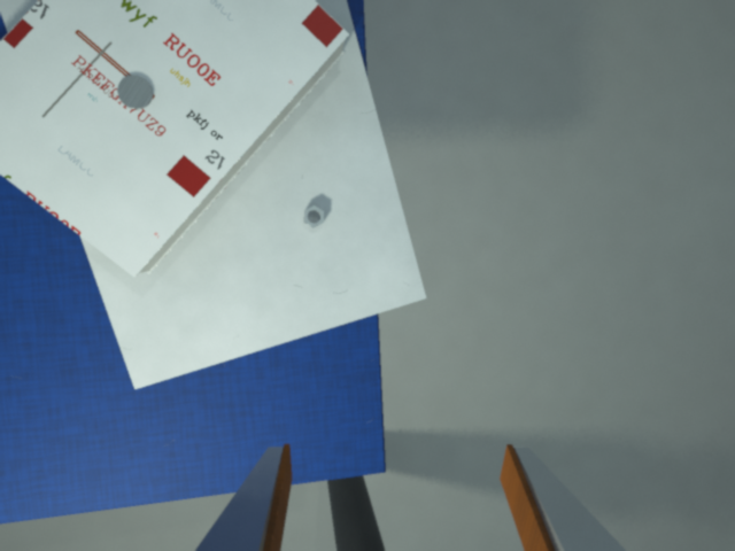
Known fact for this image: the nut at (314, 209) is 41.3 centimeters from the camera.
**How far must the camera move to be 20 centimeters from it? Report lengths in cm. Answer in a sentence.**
That would be 21.3 centimeters.

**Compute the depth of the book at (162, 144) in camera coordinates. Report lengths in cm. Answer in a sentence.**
The book at (162, 144) has a depth from the camera of 36.1 centimeters.

